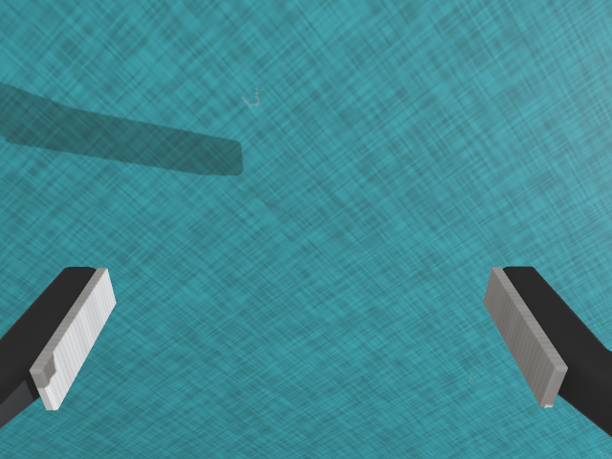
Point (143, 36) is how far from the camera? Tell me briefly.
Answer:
The scene depth at point (143, 36) is 0.115m.
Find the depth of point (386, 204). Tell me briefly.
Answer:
The z-distance from the camera to point (386, 204) is 0.14m.
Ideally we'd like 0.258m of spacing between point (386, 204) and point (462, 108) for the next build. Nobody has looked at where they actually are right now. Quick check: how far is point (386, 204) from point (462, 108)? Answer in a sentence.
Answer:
In the real scene, point (386, 204) and point (462, 108) are separated by 0.035m, point to point.
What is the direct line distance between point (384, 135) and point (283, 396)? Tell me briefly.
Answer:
The 3D distance between point (384, 135) and point (283, 396) comes to 0.111m.
